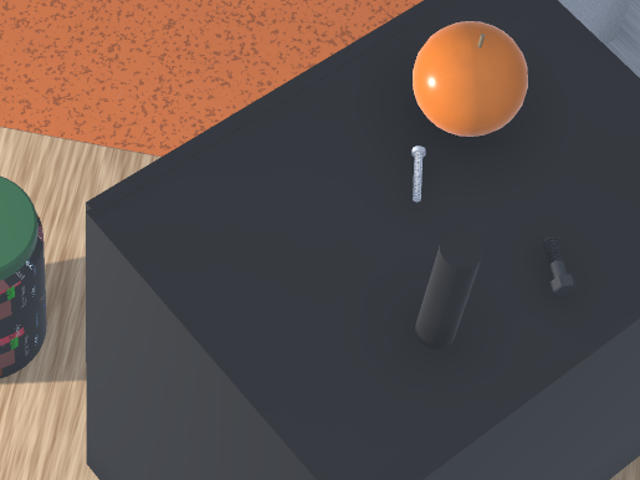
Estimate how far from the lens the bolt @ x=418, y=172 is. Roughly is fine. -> 105 cm
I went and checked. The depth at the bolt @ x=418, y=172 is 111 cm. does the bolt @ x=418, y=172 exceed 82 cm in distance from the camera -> yes
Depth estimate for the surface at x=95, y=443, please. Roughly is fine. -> 132 cm
